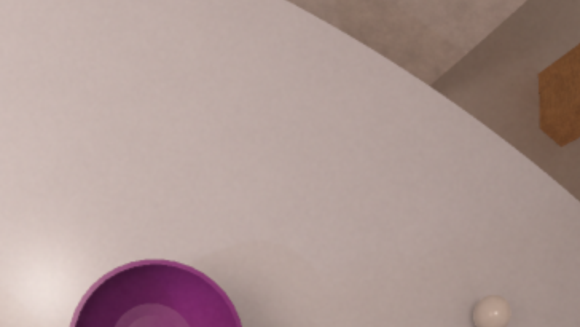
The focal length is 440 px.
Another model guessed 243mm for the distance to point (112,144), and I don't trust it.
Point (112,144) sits 289mm from the camera.
